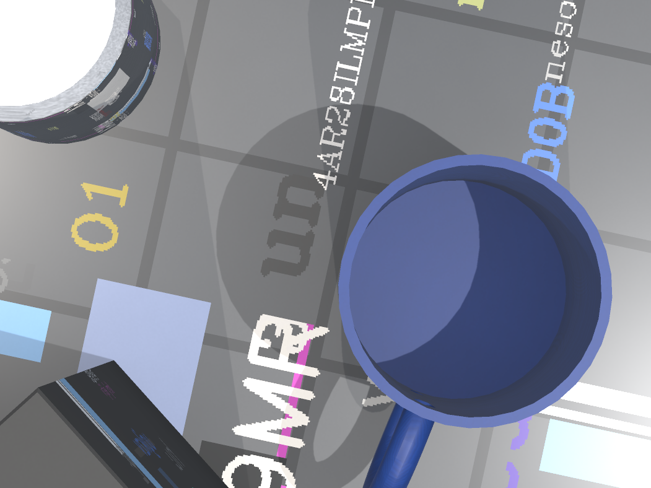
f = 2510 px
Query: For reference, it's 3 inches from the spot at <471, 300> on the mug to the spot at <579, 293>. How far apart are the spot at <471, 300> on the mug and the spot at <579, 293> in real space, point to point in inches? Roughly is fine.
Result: 3 inches
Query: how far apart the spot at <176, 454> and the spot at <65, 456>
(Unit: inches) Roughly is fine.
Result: approx. 8 inches
